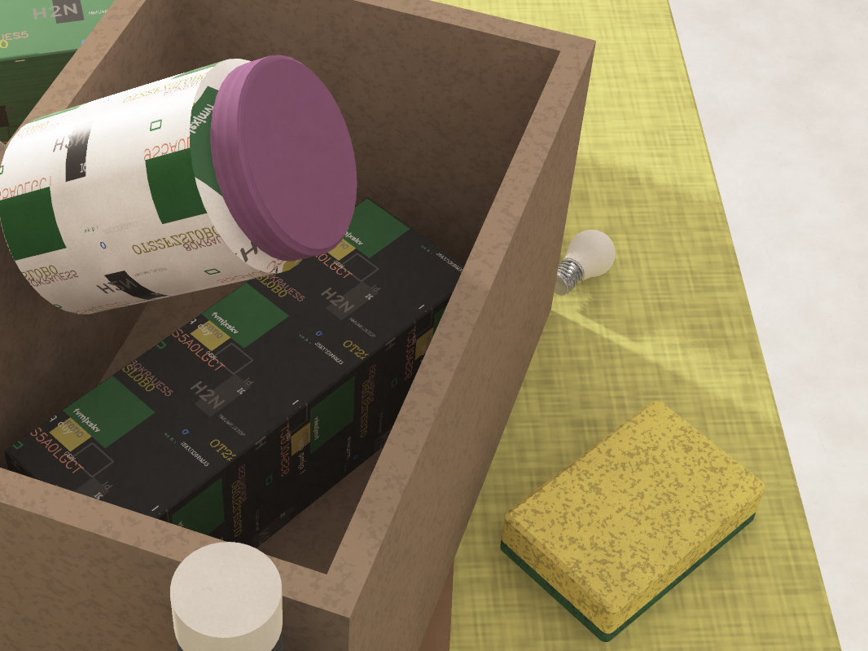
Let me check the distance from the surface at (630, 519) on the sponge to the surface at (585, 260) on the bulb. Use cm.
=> The distance is about 16.1 centimeters.
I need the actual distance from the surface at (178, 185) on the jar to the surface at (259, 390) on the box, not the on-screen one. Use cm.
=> Roughly 14 centimeters in a straight line.
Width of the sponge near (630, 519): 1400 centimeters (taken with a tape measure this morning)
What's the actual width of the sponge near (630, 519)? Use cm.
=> That 1400 centimeters doesn't fit this picture. I'd estimate 6.9 centimeters.
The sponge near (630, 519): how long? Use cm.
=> About 10.2 centimeters.
